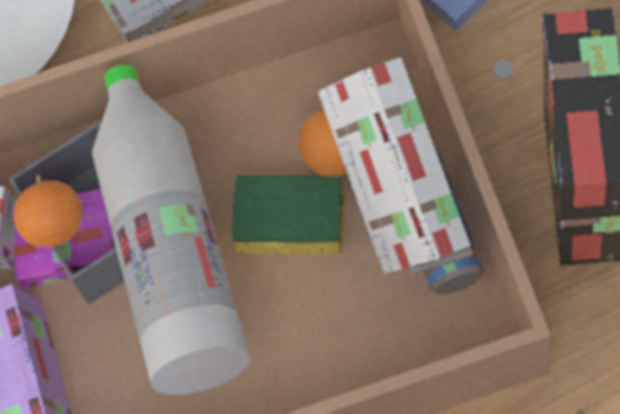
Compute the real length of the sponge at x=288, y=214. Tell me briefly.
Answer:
I'd say 0.1 m.
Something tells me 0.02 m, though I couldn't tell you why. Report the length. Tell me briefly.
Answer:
I'd say 0.1 m.
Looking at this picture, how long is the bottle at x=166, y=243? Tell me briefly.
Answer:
Around 0.32 m long.
